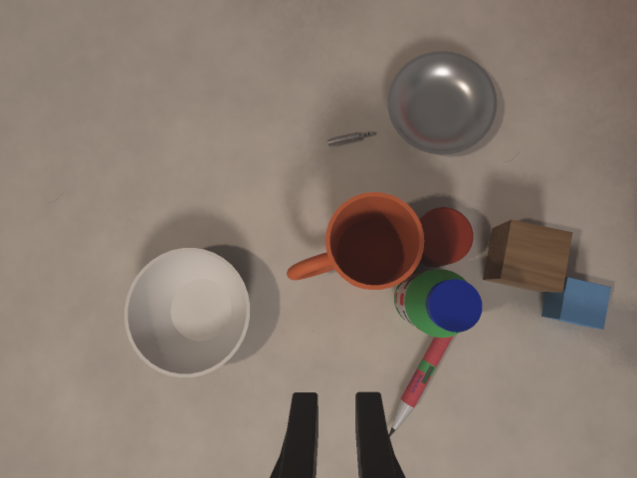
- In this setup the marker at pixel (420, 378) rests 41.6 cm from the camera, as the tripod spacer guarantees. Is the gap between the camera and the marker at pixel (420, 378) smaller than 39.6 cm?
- no
